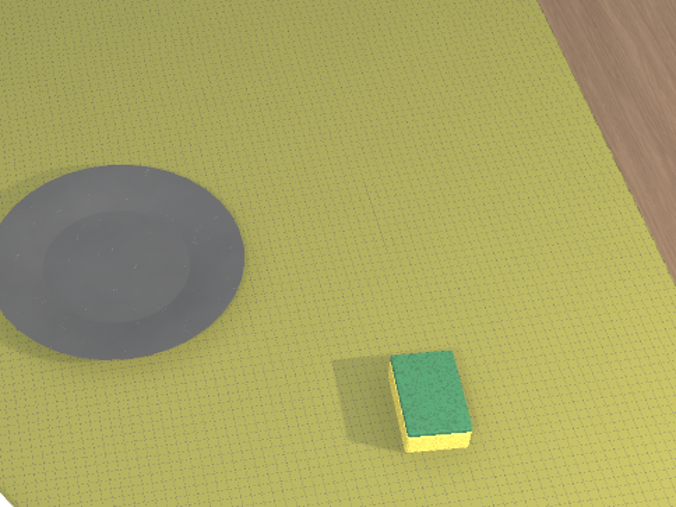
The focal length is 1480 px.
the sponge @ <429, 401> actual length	0.09 m
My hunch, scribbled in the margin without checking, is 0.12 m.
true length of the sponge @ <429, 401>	0.09 m
